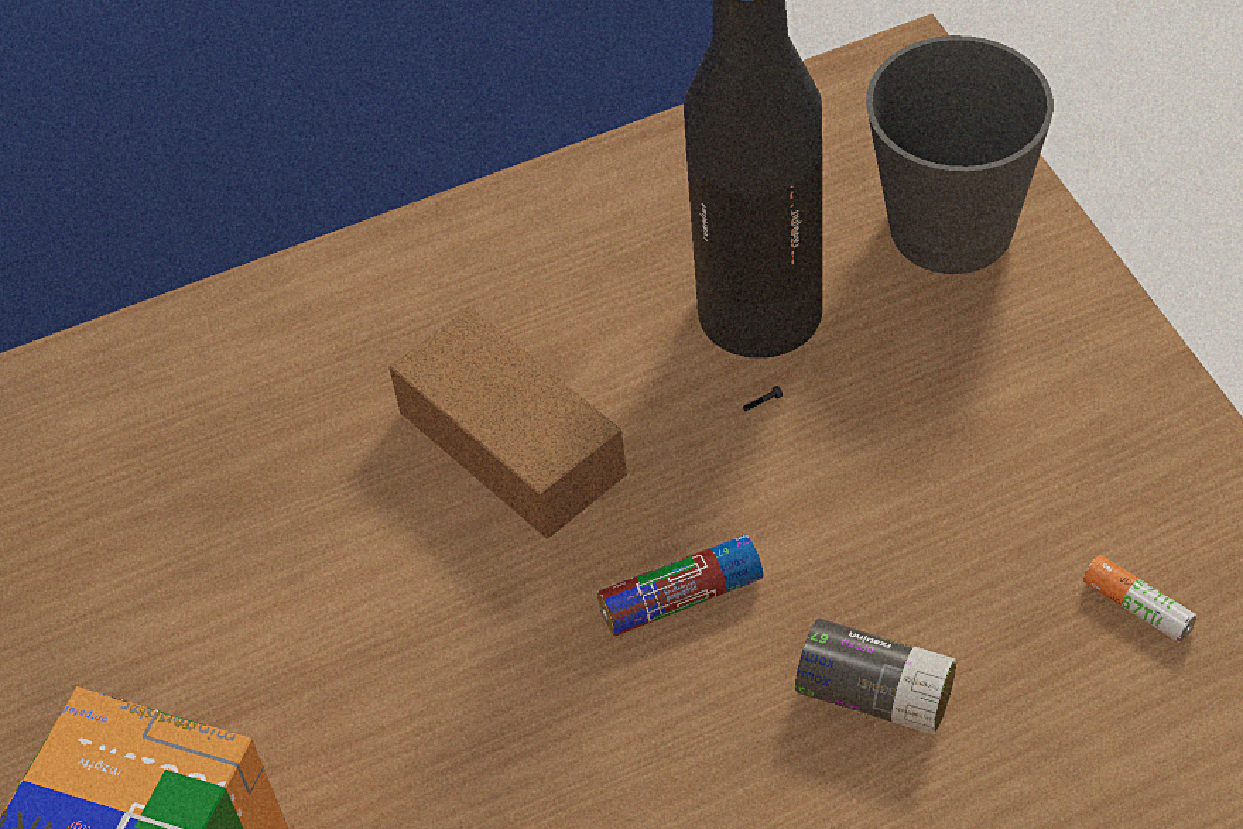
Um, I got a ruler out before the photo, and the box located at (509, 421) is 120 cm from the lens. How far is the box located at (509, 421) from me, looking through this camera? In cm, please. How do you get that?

Depth = 120.0 cm (given)
There's nothing to calculate: the depth is 120.0 cm.
